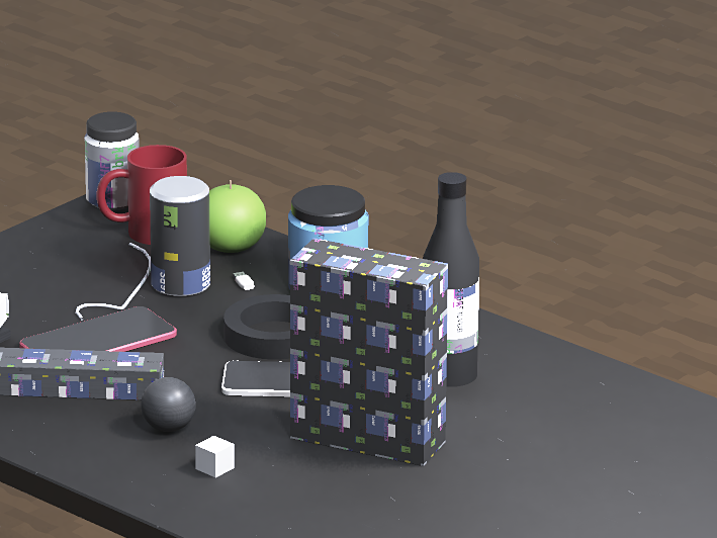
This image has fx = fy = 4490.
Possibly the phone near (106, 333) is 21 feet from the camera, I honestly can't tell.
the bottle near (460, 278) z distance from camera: 15.5 feet
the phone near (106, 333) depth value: 16 feet
